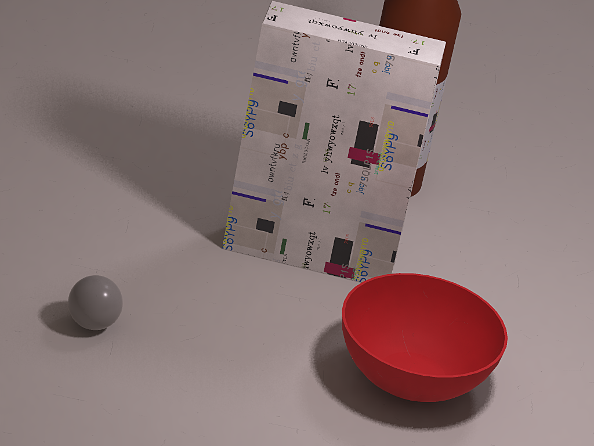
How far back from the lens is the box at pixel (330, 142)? about 2.46 m
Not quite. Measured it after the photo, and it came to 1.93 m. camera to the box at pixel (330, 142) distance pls 1.93 m
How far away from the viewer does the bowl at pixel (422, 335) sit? about 1.94 m
